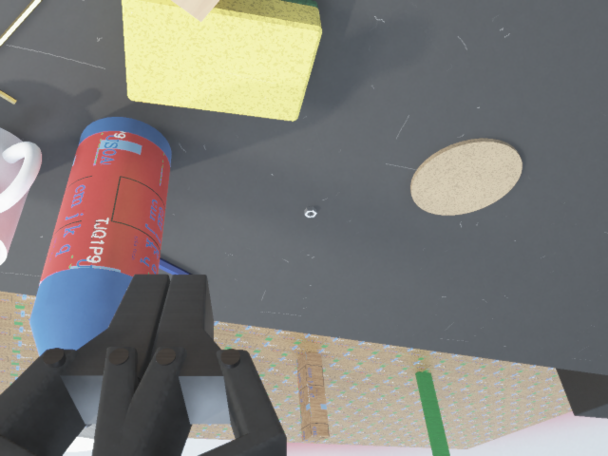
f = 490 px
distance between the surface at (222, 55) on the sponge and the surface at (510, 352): 70.1 centimetres
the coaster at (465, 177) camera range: 43 centimetres
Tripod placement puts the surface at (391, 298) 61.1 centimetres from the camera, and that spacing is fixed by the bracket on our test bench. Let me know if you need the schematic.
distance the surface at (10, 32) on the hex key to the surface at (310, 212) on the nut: 26.5 centimetres
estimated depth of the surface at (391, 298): 61.1 centimetres
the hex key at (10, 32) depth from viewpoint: 29.3 centimetres
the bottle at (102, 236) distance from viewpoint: 29.2 centimetres
